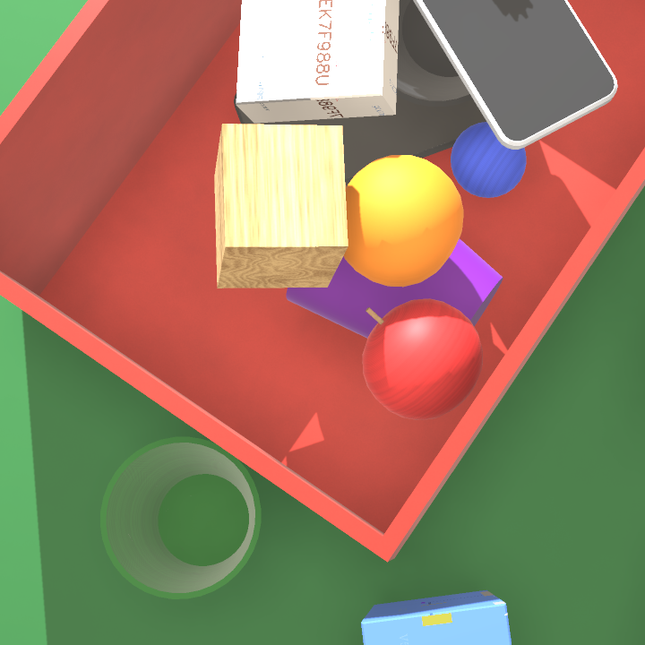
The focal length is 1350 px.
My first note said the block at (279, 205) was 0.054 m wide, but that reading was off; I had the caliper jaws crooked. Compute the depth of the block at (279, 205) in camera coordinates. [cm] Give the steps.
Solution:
True size ~ 6.0 cm
Edge pixels: (215, 206), (345, 204)
Size in the image = sqrt((345 - 215)**2 + (206 - 204)**2) = 130 px
Distance from the camera = focal length * true size / size in the image = 1350 * 6.0 / 130 = 62.3 cm
